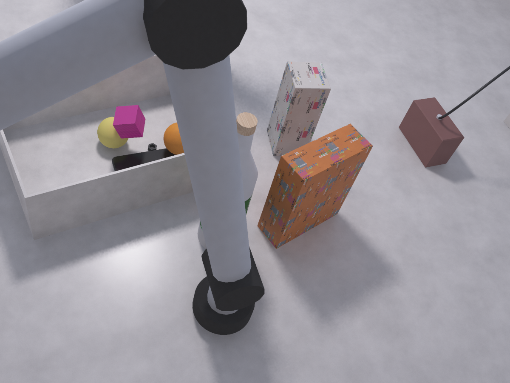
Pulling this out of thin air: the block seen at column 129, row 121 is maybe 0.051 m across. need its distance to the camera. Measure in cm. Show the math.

Actual size ≈ 6.0 cm
Opposite edges: (113, 122), (144, 120)
Size in pixels = √((144 - 113)² + (122 - 120)²) = 31 px
Focal length ≈ 570 px
Depth = focal length · actual size / size in pixels = 570 · 6.0 / 31 = 110.3 cm
